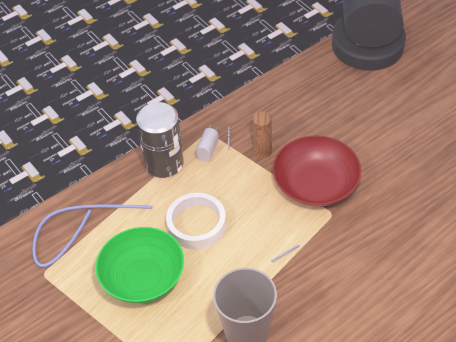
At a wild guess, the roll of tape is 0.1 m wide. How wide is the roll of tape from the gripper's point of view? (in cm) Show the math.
Distance ≈ 144.5 cm
Edges: (166, 220), (225, 220)
Apparent size = 225 - 166 = 59 px
Focal length ≈ 920 px
True size = distance × apparent size / focal length = 144.5 × 59 / 920 = 9.3 cm
